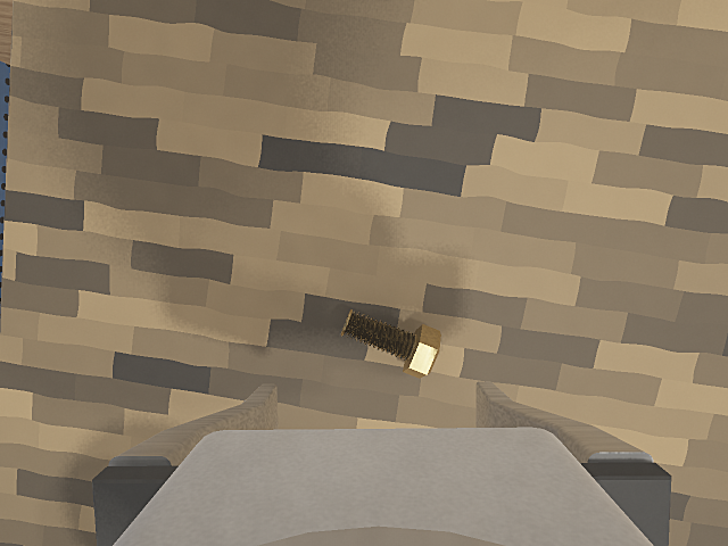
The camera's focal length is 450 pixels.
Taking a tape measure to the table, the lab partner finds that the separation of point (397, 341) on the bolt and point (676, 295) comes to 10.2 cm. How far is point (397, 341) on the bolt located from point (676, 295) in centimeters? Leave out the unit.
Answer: 10.2
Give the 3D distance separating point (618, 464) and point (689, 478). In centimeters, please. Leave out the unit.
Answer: 13
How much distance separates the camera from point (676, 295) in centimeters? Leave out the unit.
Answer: 16.2
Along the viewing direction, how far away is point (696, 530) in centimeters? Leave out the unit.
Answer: 17.3
